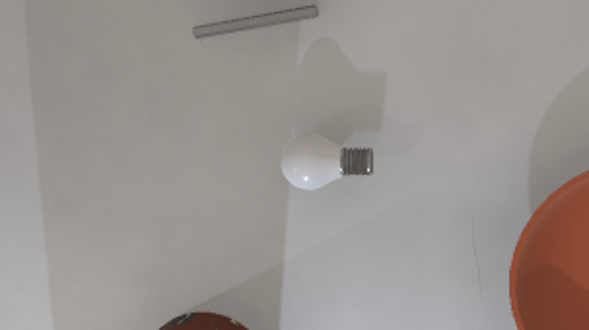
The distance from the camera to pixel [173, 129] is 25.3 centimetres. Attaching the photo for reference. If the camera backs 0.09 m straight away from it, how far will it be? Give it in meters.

0.343 m

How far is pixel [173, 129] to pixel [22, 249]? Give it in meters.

0.094 m

